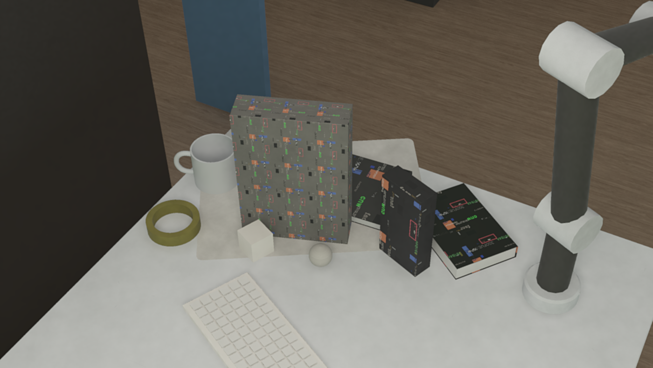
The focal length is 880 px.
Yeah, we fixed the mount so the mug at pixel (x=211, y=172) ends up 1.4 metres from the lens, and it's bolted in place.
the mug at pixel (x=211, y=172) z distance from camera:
1.4 metres
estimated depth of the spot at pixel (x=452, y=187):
1.4 metres
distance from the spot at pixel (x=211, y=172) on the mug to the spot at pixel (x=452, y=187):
0.4 metres
